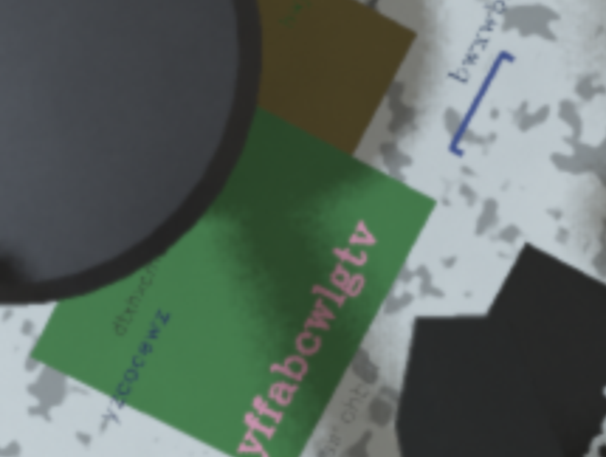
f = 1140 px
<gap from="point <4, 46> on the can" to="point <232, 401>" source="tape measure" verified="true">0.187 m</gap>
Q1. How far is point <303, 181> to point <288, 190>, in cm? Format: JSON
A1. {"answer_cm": 0.5}

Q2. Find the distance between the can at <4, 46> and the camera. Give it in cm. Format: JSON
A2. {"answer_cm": 20.6}

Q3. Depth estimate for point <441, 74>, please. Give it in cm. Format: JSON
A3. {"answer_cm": 36.7}

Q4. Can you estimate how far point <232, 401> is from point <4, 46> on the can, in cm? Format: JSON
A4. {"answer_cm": 18.7}

